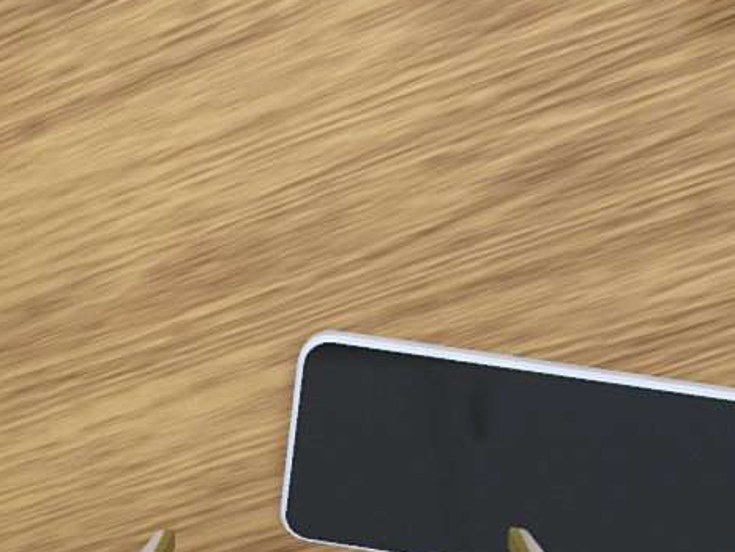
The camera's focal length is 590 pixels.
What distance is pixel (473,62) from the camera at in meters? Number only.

0.176

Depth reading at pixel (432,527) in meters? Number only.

0.194

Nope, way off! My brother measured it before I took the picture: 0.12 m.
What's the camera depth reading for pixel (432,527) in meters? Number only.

0.12

